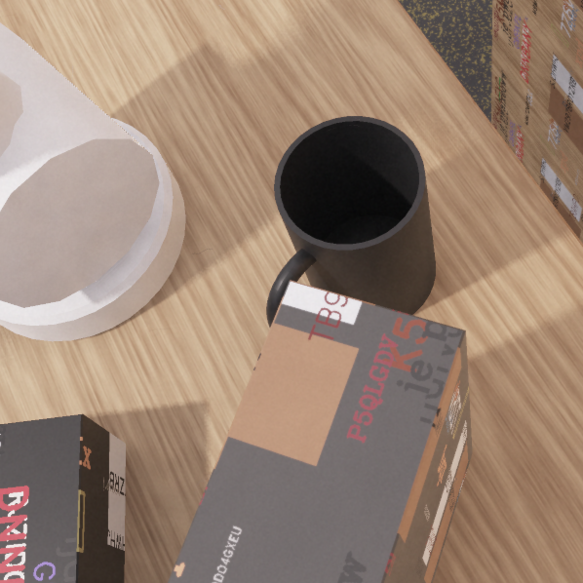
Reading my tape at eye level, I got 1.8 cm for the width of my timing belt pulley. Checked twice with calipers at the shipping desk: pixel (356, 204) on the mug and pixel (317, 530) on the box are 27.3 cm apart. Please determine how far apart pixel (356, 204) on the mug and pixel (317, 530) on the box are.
27.3 cm
